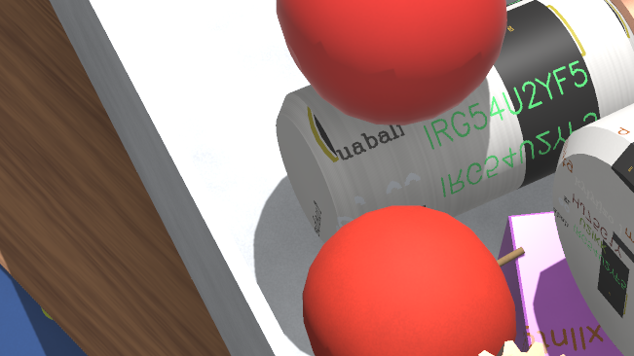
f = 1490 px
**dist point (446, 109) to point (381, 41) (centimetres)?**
about 4.4 cm

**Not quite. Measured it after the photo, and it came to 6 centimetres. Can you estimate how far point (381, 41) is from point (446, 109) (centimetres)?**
6 cm

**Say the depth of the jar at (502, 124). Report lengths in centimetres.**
about 72.6 cm

